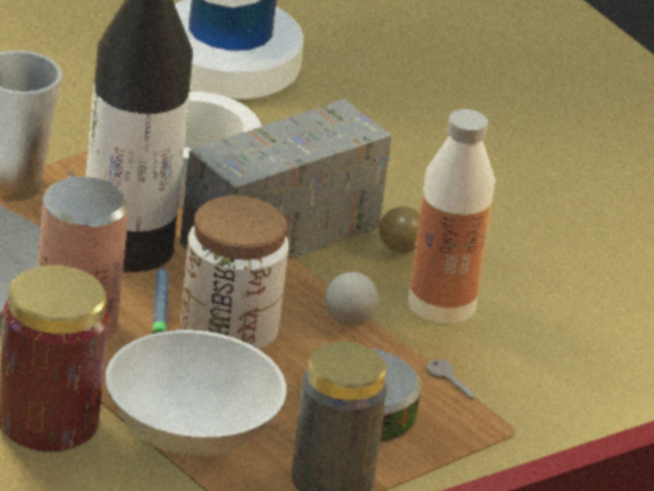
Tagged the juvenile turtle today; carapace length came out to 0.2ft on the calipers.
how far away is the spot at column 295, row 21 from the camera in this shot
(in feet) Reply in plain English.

Close to 11.8ft.

